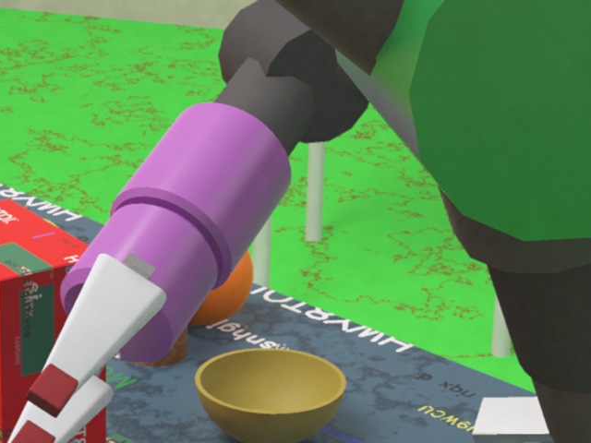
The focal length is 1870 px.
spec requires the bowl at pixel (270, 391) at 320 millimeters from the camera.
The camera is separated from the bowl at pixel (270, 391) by 1177 millimeters.
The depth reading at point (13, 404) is 948 millimeters.
